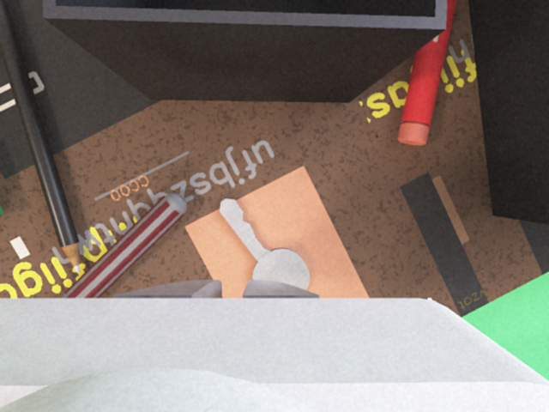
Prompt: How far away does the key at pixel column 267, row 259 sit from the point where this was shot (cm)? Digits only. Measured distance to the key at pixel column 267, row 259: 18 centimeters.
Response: 18

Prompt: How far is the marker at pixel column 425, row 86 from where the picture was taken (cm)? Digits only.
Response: 16.9

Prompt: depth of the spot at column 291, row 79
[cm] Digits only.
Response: 13.7

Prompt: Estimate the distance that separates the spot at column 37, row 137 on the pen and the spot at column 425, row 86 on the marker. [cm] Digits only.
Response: 17.2

